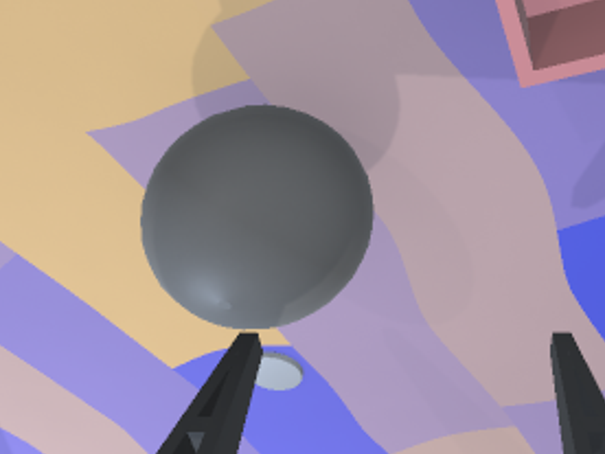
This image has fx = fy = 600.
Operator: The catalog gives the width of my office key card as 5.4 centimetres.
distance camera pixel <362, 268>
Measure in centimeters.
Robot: 16.3 centimetres
